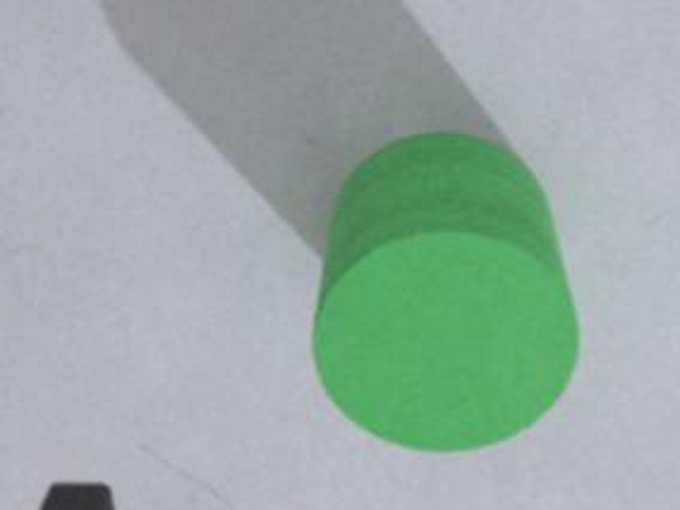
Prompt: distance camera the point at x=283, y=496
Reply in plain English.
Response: Looks like 10.3 inches.

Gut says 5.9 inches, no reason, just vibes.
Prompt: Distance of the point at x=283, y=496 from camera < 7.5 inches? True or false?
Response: False

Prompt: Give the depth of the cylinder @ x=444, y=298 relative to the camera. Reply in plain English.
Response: 7.2 inches from the camera.

